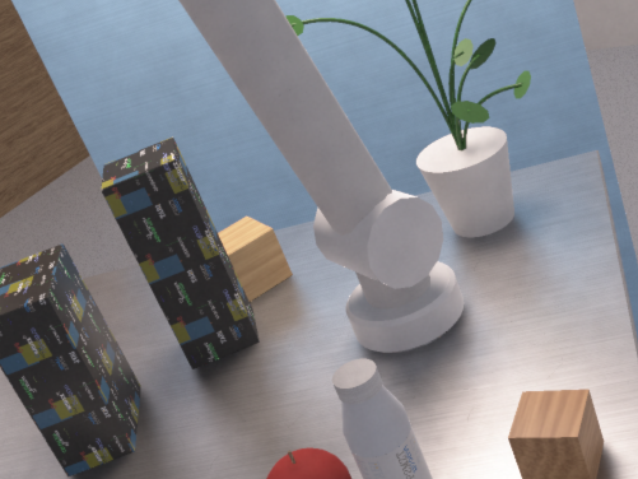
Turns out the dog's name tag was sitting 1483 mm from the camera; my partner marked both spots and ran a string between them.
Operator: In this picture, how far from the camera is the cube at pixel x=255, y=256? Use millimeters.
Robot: 1042 mm
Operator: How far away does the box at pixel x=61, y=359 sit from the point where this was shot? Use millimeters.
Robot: 838 mm
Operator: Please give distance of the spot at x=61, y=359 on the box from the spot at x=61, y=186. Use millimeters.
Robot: 3826 mm
